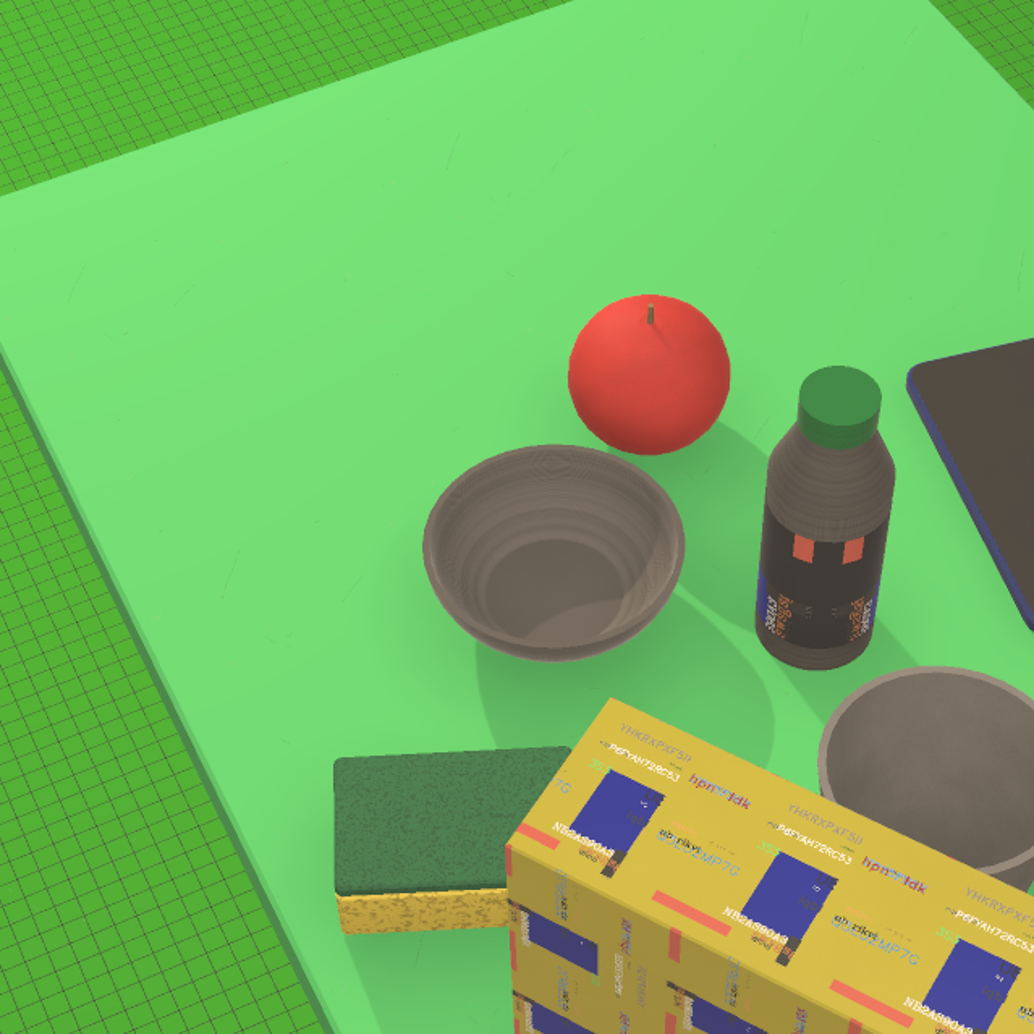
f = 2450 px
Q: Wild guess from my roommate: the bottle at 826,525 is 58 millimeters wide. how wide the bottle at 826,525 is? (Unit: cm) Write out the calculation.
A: Distance from the camera ≈ 93.3 cm
Edge pixels: (765, 510), (887, 526)
Span in pixels = √((887 − 765)² + (526 − 510)²) = 123 px
Real span = distance from the camera × span in pixels ÷ focal length = 93.3 × 123 ÷ 2450 = 4.7 cm
